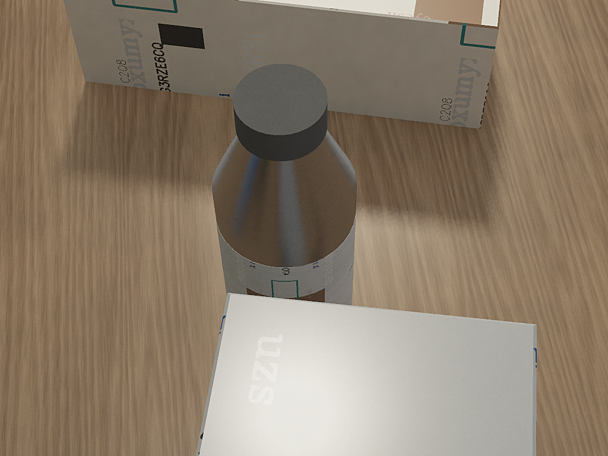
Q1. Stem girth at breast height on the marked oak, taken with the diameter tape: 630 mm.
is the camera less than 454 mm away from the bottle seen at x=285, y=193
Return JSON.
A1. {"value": true}

